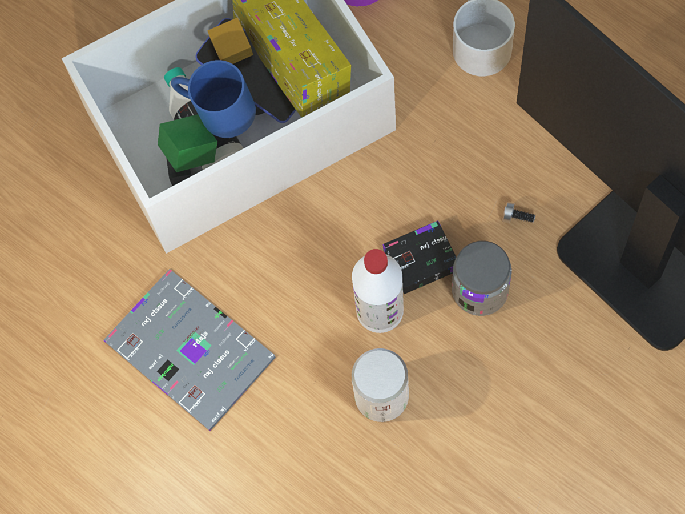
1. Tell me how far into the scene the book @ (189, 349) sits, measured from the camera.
roughly 2.12 m
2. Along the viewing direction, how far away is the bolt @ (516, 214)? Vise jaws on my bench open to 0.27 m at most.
roughly 2.15 m
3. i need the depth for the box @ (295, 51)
roughly 2.07 m
